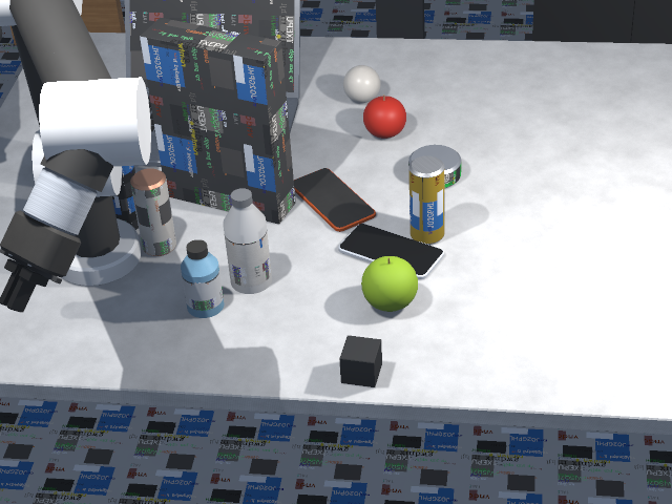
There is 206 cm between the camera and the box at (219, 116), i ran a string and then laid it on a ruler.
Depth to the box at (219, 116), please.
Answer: According to the information above, 206 cm.
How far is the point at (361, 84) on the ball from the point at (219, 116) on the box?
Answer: I get 38 cm.
